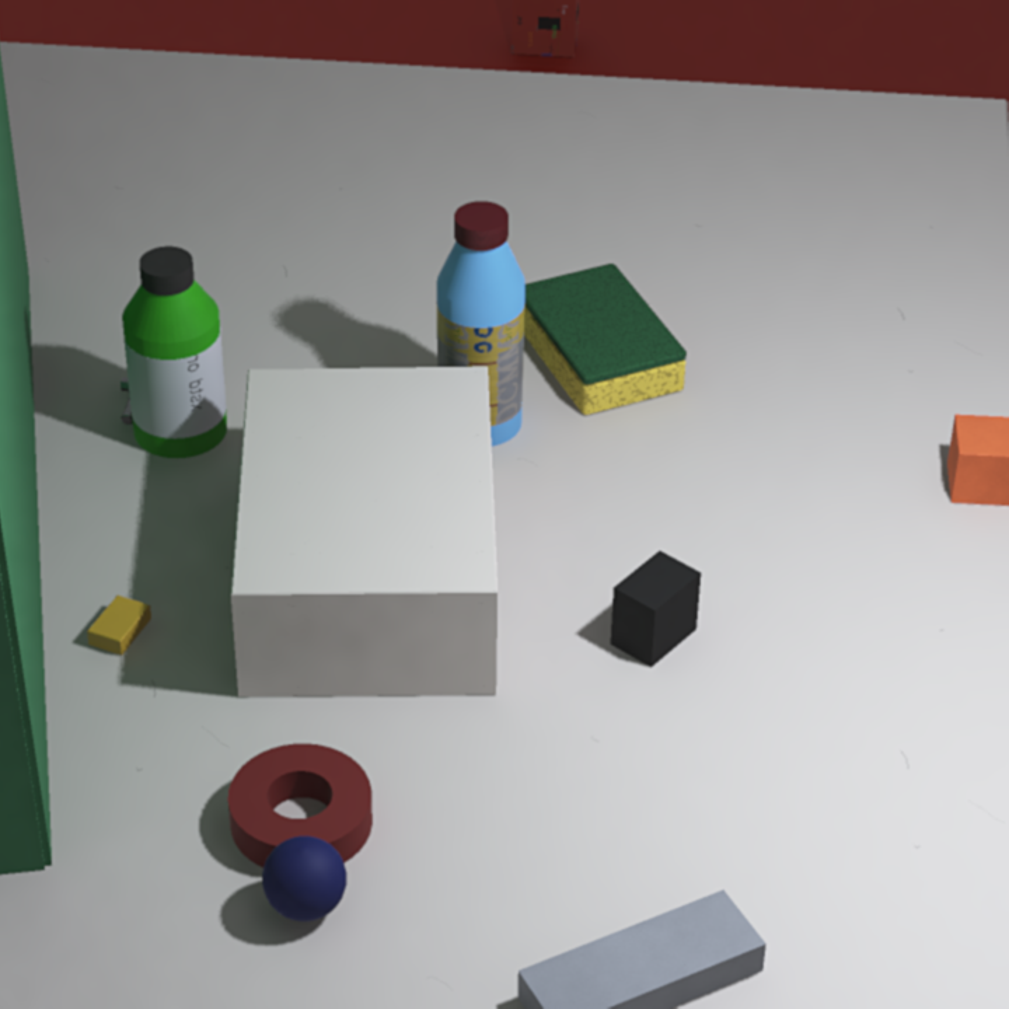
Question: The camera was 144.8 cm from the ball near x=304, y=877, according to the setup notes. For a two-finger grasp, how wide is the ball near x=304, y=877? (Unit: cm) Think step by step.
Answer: Distance from the camera = 144.8 cm, as given
Edges: (262, 877), (345, 877)
Apparent size = 345 - 262 = 83 px
Focal length ~ 2540 px
True size = distance from the camera * apparent size / focal length = 144.8 * 83 / 2540 = 4.7 cm
